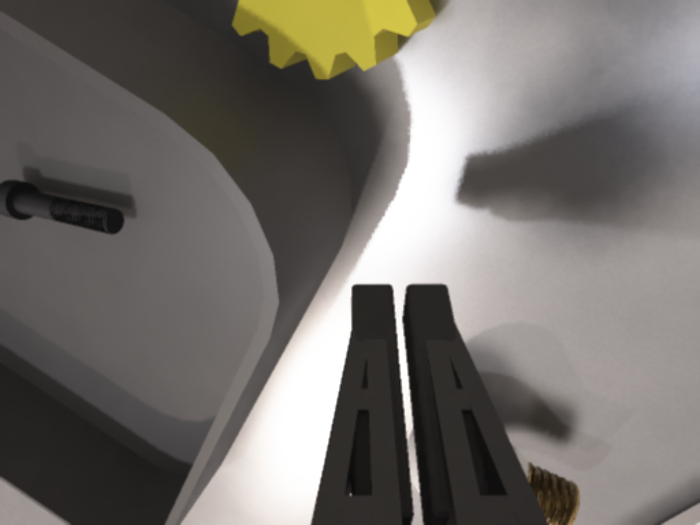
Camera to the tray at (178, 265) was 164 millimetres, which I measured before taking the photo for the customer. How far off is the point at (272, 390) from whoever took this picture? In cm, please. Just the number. 18.4
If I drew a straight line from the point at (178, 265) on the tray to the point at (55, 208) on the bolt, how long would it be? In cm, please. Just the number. 4.2
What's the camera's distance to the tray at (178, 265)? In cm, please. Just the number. 16.4
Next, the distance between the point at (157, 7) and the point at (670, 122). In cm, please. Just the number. 11.6
